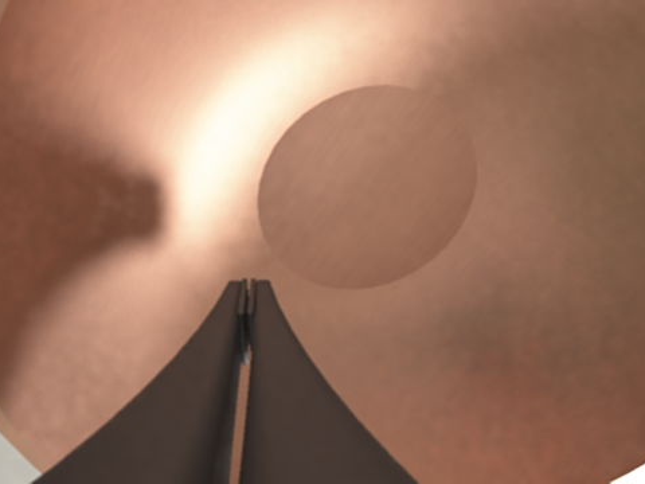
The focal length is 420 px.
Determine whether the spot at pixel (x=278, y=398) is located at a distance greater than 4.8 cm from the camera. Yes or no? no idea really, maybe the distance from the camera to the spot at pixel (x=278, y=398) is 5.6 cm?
Yes
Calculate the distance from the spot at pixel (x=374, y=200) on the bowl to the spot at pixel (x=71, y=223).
About 9.2 cm
